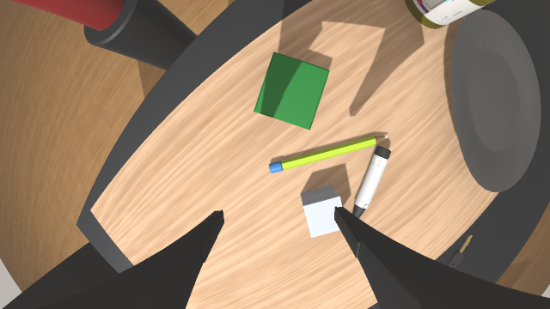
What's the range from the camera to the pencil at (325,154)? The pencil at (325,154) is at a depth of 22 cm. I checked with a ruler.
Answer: 22 cm
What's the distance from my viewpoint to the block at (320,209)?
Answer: 20.3 cm
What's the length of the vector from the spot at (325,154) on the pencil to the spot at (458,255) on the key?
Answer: 29.3 cm
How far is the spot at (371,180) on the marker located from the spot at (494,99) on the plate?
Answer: 24.1 cm
